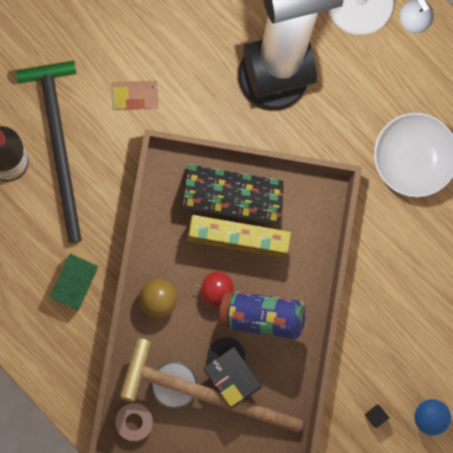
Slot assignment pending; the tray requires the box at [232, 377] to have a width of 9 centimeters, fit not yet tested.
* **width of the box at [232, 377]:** 7 centimeters
